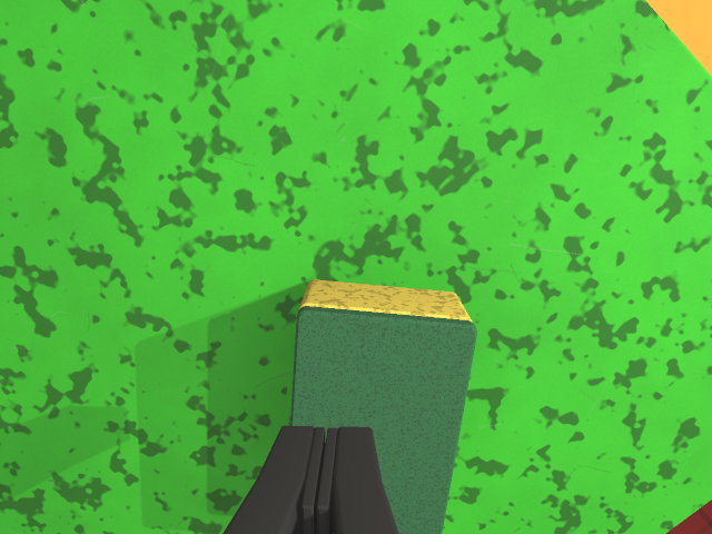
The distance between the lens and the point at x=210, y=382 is 21.4 centimeters.
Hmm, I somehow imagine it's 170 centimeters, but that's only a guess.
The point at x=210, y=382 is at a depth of 21.4 centimeters.
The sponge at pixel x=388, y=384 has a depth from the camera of 17 centimeters.
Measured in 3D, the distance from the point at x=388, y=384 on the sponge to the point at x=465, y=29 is 13.2 centimeters.
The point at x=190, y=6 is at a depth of 17.1 centimeters.
